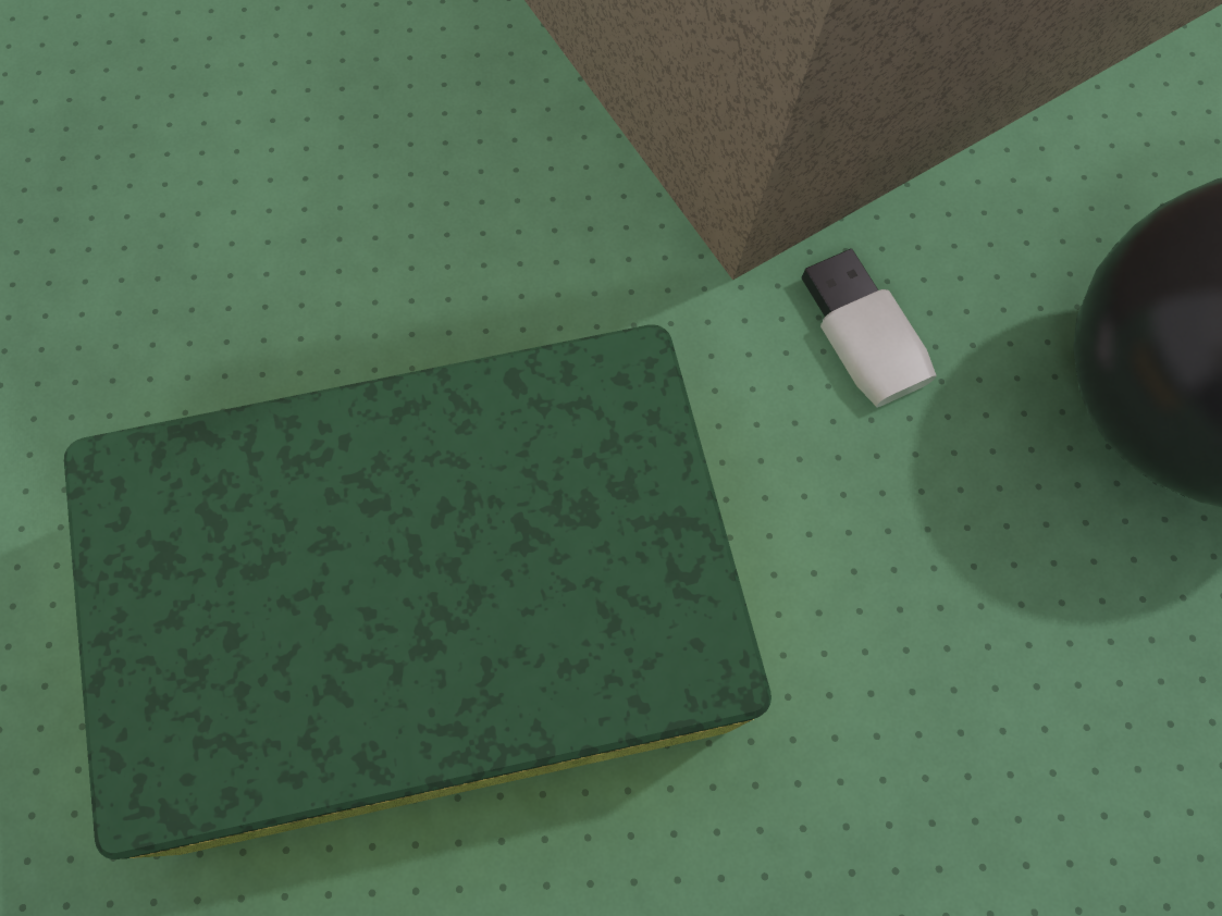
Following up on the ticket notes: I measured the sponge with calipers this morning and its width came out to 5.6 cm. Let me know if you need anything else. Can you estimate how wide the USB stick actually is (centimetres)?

1.2 cm wide.

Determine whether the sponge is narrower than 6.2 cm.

Yes.

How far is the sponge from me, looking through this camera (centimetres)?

The camera is 14.3 cm from the sponge.

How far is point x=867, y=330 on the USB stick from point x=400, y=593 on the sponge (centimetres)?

It comes to 8.8 cm.

